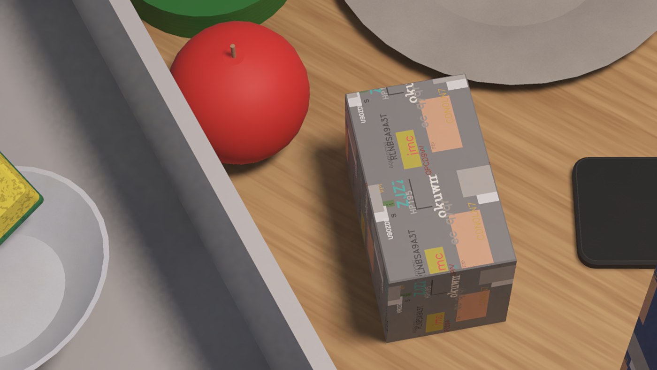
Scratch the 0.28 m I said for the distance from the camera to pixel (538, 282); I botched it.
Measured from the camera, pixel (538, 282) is 0.93 m away.
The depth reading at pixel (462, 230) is 0.86 m.
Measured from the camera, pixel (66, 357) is 0.91 m away.
